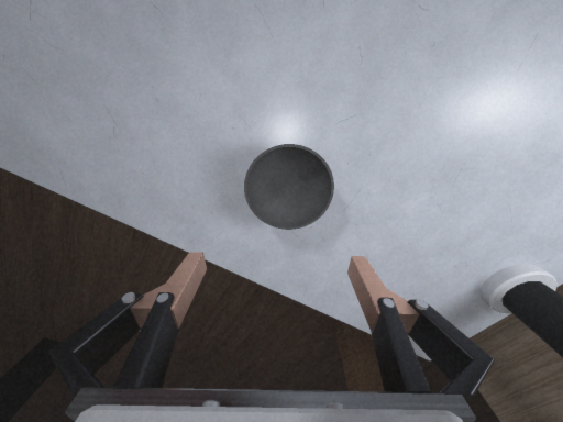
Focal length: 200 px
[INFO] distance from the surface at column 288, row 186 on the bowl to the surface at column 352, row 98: 12 cm
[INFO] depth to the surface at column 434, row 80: 20 cm
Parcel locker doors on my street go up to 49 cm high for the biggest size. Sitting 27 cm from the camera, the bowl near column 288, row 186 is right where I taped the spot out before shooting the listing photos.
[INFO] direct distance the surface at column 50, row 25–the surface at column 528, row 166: 58 cm
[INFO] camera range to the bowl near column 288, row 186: 27 cm
